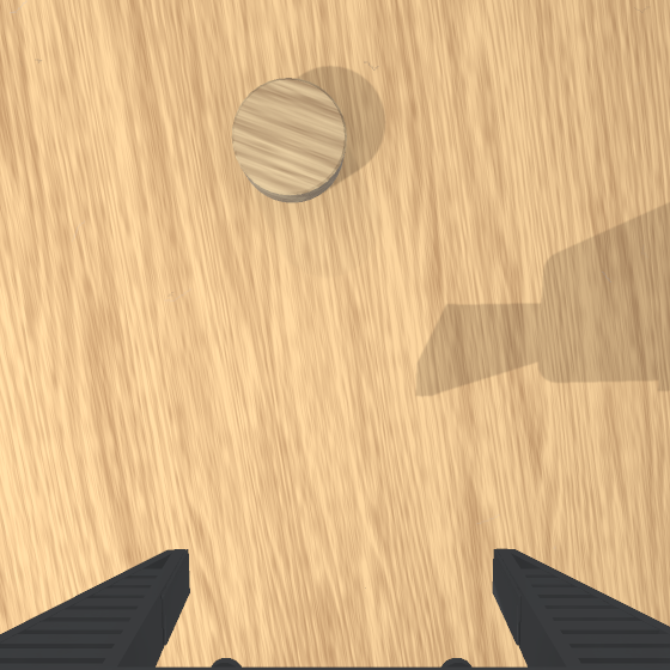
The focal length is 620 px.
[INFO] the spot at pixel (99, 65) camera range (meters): 0.235
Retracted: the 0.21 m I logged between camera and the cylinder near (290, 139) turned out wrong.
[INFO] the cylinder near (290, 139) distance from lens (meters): 0.217
